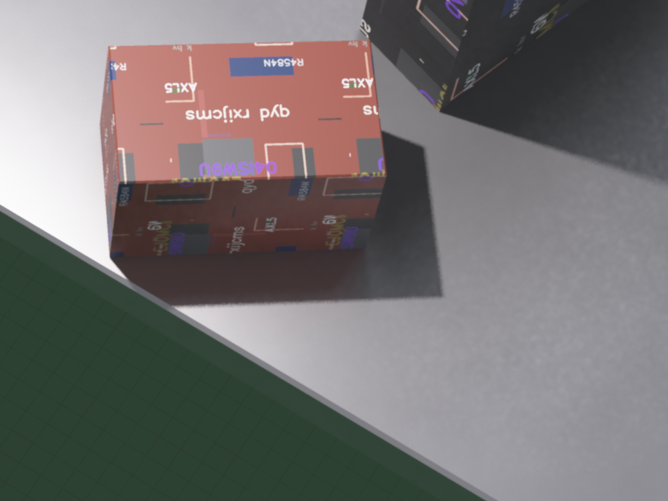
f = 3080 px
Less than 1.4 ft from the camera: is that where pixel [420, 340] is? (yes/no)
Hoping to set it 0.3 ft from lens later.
No
